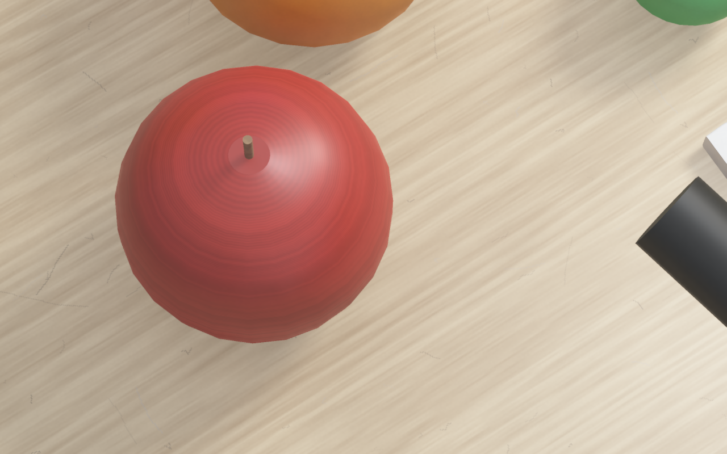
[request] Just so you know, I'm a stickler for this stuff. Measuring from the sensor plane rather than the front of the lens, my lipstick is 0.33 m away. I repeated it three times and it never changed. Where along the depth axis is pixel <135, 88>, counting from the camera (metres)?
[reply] 0.661 m
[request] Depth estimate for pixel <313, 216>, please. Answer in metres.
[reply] 0.577 m
